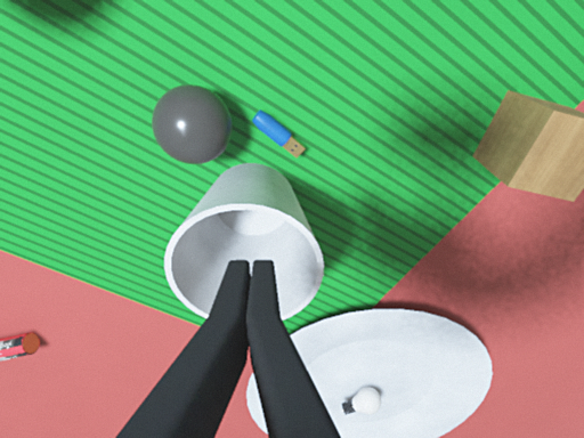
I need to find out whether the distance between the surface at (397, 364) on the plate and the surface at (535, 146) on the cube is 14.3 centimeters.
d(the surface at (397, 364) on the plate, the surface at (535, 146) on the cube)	23.6 centimeters
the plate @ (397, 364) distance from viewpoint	35.1 centimeters
